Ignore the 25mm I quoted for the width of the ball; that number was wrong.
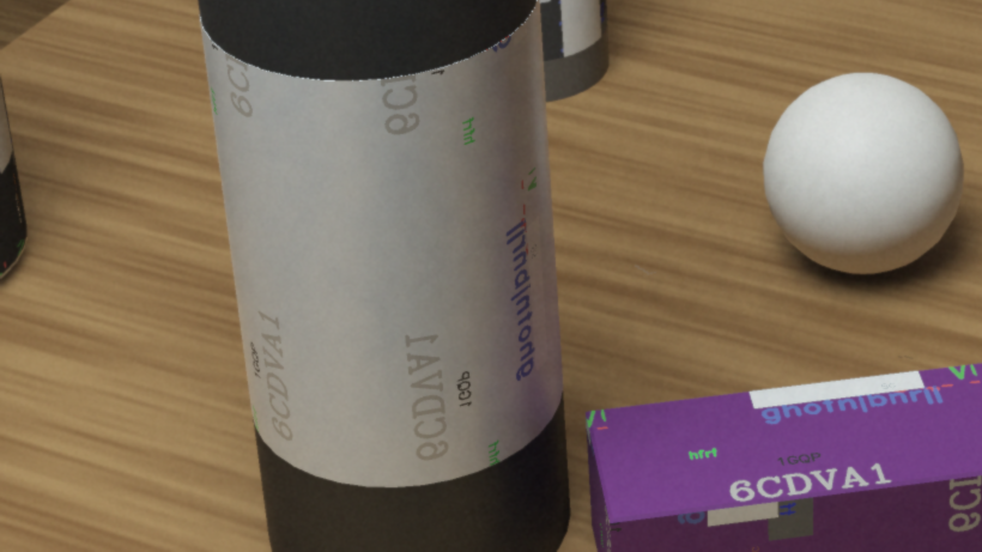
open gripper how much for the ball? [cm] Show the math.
Distance: about 78.7 cm
Endpoints: (764, 173), (963, 173)
Apparent size = 963 - 764 = 199 px
Focal length: about 2830 px
True size = distance * apparent size / focal length = 78.7 * 199 / 2830 = 5.5 cm
